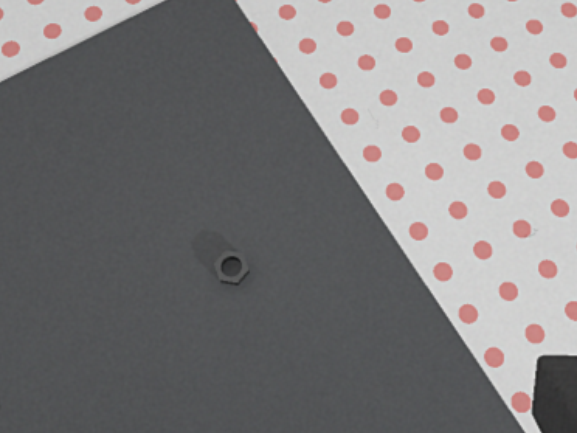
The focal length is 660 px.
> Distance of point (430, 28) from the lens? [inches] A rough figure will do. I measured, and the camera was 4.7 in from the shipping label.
9
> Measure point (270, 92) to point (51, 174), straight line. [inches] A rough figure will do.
3
